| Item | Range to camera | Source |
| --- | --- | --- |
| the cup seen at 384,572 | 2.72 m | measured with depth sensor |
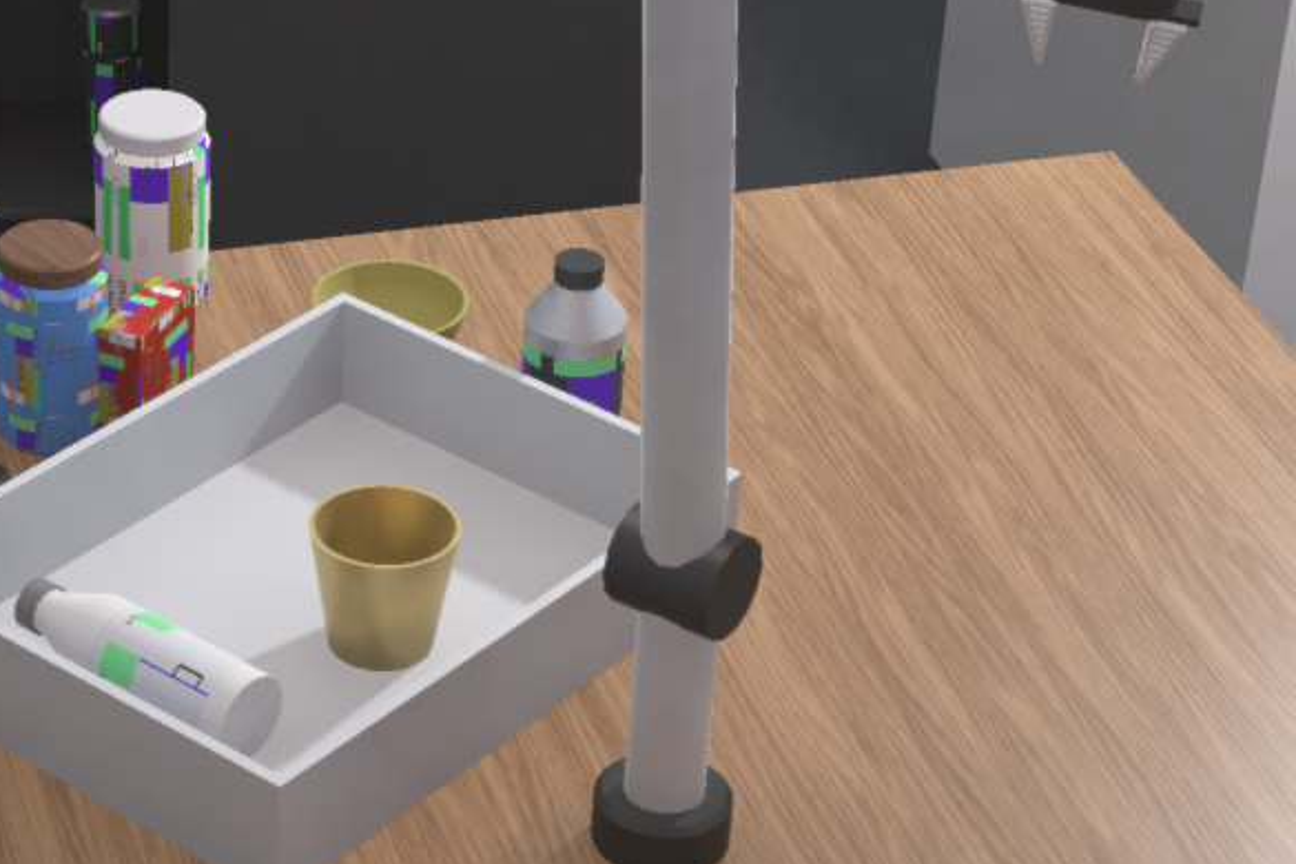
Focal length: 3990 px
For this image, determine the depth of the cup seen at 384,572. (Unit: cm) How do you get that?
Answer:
Depth = 272.0 cm (as stated)
Answer: 272.0 cm
